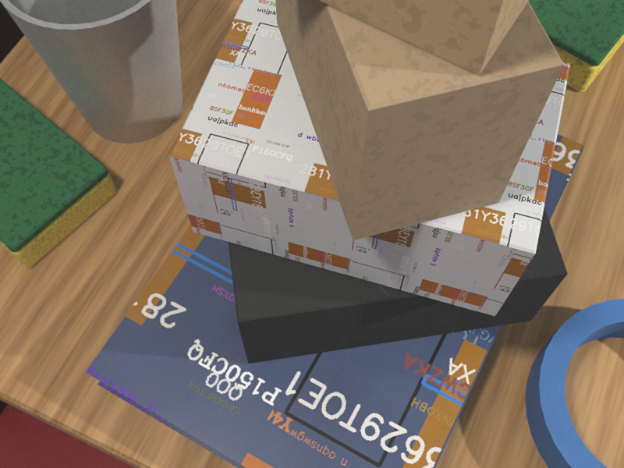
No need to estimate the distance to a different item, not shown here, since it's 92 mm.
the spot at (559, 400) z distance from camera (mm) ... 325
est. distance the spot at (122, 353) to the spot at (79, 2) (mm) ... 193
